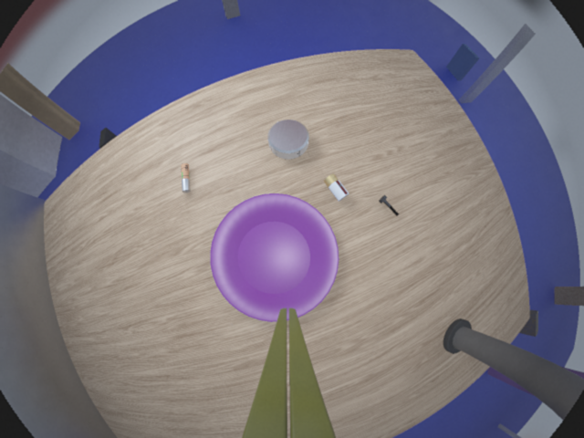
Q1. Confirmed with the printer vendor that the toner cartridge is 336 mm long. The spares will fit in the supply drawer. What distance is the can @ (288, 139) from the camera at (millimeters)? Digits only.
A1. 400

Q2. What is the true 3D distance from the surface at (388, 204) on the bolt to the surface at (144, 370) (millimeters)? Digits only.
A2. 703

